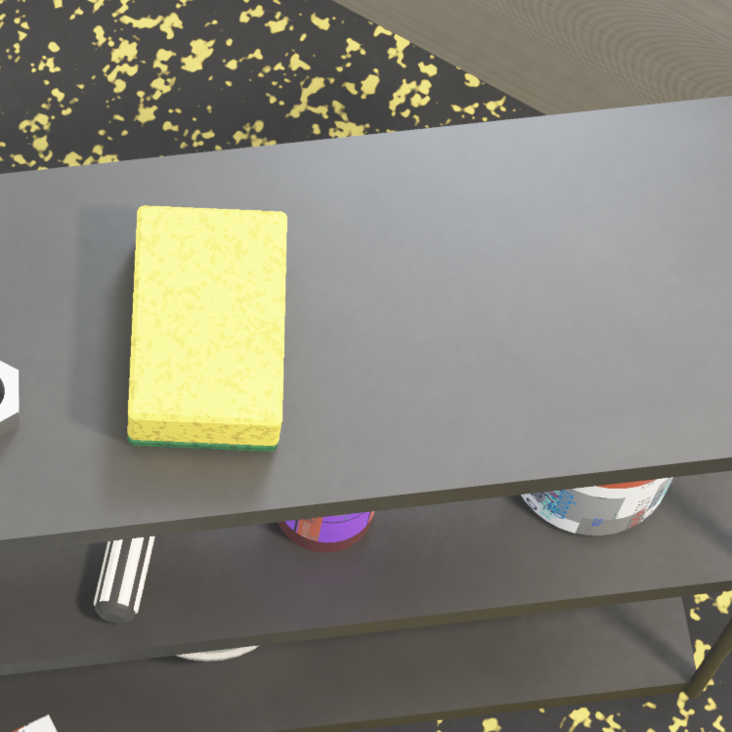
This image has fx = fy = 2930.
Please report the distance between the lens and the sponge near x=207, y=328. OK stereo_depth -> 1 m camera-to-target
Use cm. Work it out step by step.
Distance ~ 100.0 cm (your figure)
No estimate is needed, so the answer is 100.0 cm.
